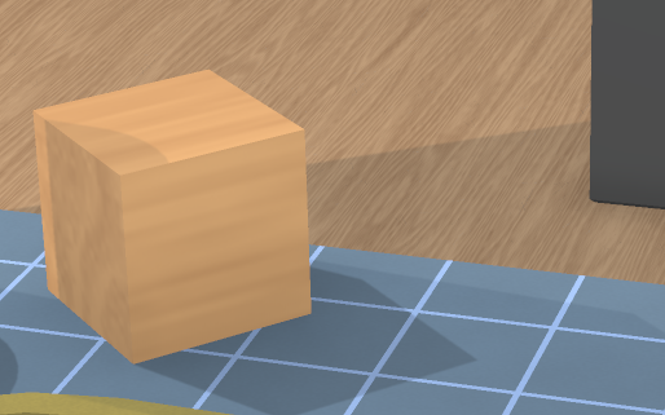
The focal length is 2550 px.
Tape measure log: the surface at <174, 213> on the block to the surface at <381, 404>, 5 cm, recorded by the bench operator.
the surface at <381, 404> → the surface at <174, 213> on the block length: 5 cm
